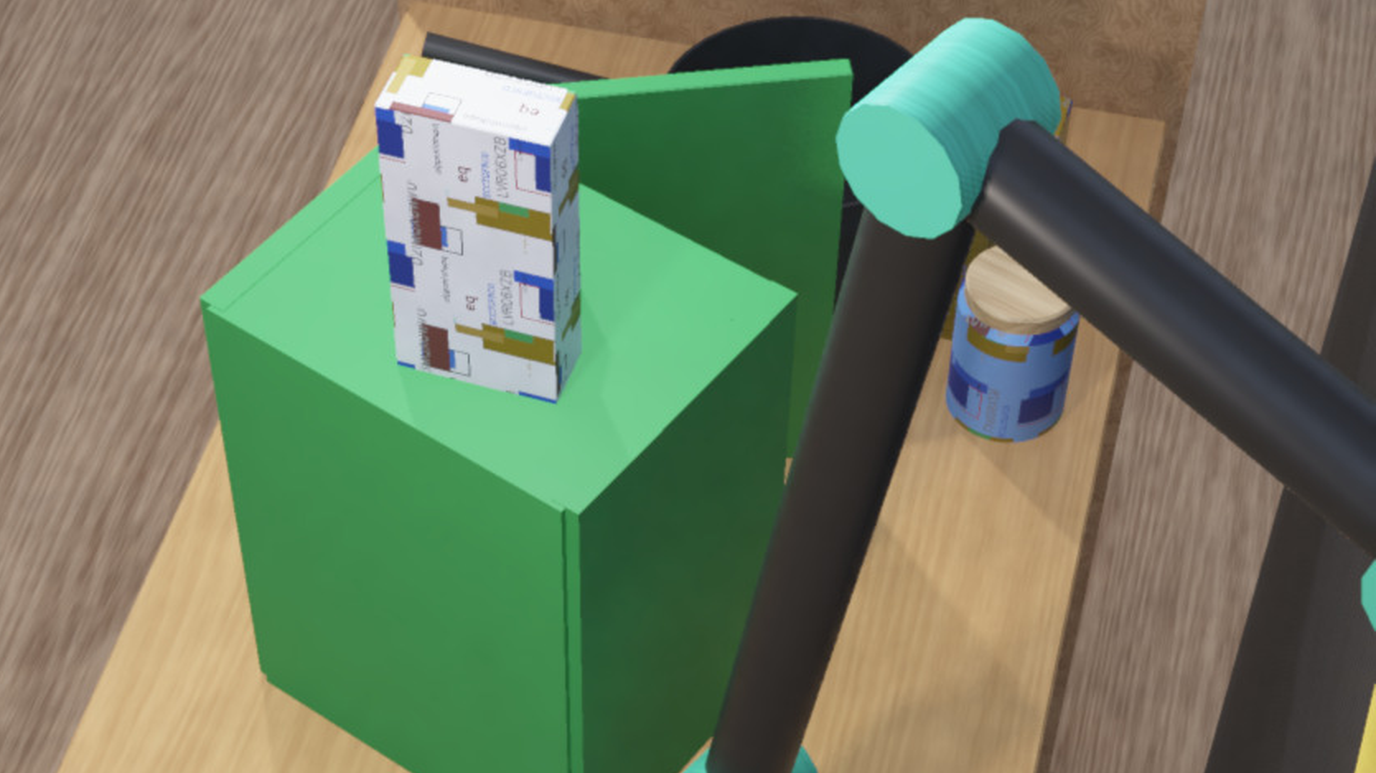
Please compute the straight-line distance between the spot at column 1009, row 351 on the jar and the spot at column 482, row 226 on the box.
around 0.55 m
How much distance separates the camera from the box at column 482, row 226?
around 1.42 m
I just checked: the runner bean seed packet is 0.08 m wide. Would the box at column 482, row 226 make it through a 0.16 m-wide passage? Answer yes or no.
yes
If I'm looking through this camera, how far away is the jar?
around 1.85 m
